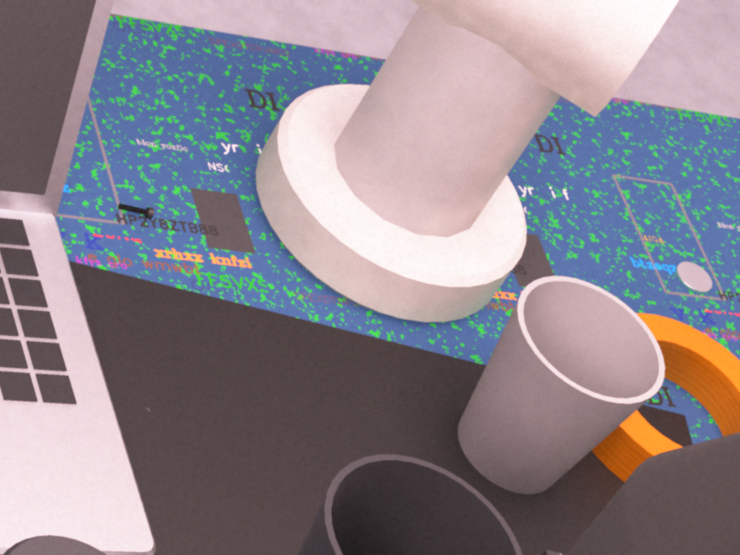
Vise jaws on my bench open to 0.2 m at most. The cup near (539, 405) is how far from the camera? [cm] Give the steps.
Real size ~ 10.5 cm
Endpoints: (464, 452), (628, 307)
Apparent size = sqrt((628 - 464)**2 + (452 - 307)**2) = 219 px
Focal length ~ 2630 px
Distance = focal length * real size / apparent size = 2630 * 10.5 / 219 = 126.1 cm
